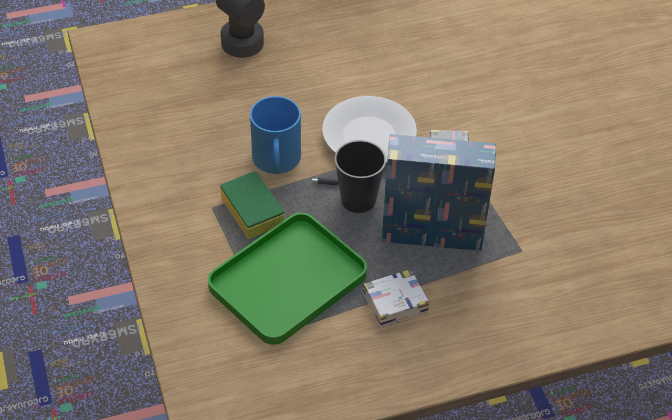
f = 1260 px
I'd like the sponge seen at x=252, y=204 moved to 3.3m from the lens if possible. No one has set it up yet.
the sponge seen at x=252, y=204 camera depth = 2.1m
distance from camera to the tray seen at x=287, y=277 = 2.1m
